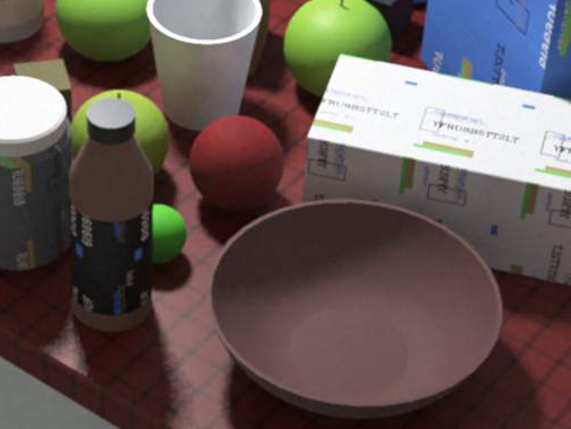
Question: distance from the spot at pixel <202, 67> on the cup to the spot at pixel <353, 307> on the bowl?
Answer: 0.22 meters

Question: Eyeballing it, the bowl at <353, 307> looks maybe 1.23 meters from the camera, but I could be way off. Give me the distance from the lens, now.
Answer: 1.28 meters

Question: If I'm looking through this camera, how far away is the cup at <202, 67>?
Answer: 1.37 meters

